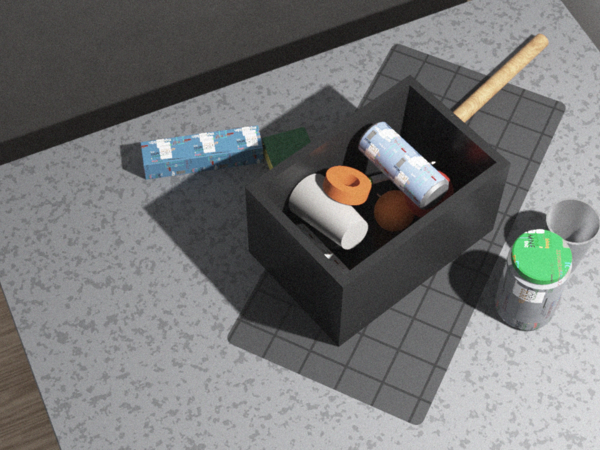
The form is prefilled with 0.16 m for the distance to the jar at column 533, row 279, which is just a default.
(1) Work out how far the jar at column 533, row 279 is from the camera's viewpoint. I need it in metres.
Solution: The z-distance from the camera to the jar at column 533, row 279 is 1.58 m.
